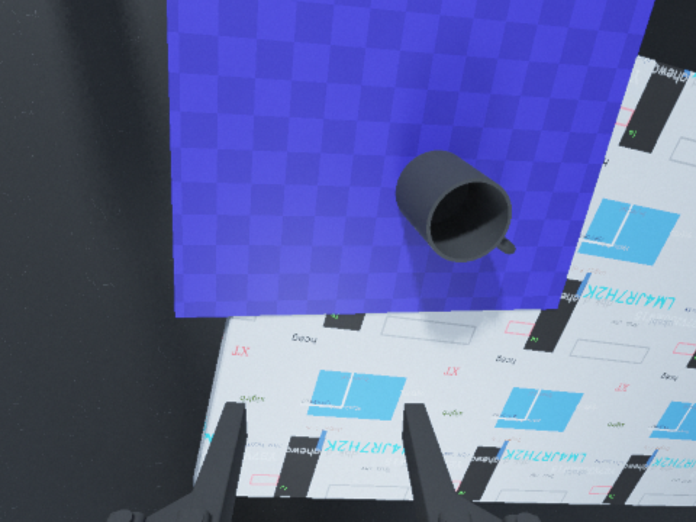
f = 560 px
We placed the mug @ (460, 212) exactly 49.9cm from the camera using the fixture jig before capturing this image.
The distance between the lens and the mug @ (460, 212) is 49.9cm.
